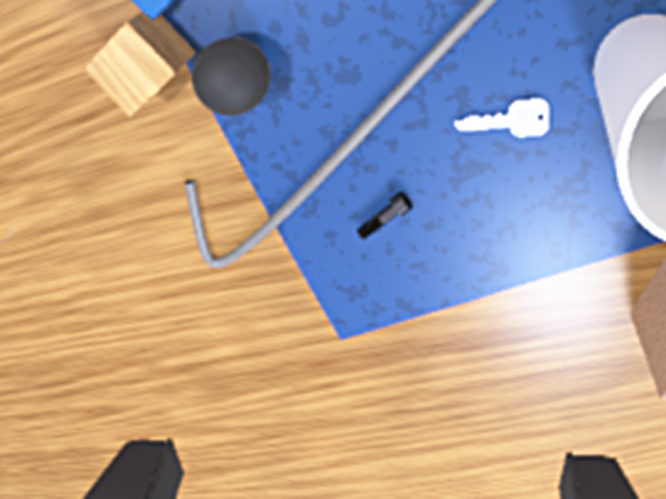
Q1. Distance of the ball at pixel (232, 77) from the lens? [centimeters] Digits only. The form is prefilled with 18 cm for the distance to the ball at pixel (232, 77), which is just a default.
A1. 32.7

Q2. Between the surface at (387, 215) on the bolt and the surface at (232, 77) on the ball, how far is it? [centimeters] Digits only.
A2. 11.9

